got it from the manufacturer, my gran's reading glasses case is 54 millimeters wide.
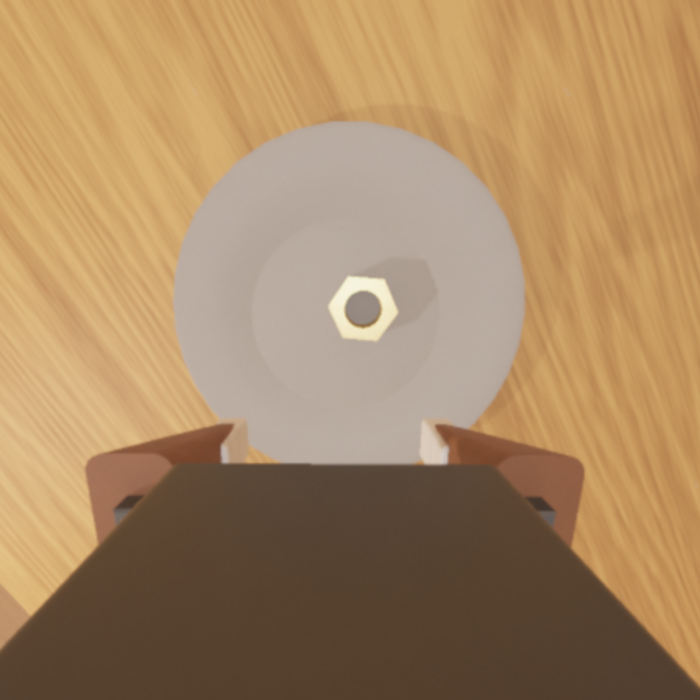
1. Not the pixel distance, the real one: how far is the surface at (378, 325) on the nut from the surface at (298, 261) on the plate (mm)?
around 71 mm
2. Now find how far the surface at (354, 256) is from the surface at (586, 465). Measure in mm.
around 238 mm
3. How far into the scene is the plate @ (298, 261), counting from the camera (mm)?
around 227 mm
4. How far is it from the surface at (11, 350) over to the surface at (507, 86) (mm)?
around 396 mm
